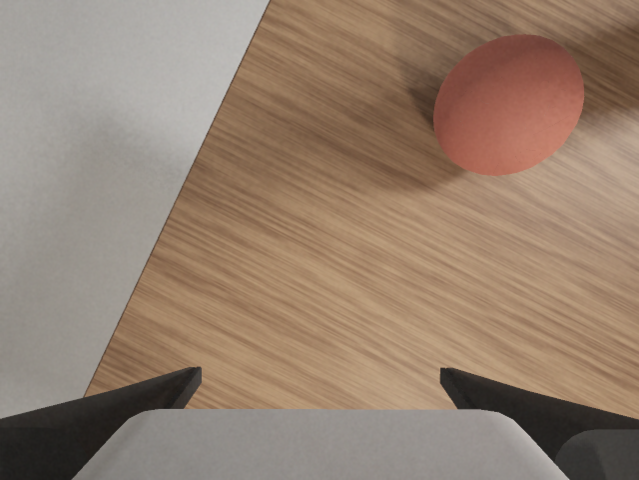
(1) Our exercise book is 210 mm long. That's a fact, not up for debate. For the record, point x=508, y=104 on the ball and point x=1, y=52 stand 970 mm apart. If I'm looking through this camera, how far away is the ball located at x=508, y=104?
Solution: About 122 mm.
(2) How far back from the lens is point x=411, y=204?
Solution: About 181 mm.
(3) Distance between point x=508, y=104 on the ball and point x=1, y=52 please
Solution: 970 mm.
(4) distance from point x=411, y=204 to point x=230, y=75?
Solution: About 625 mm.
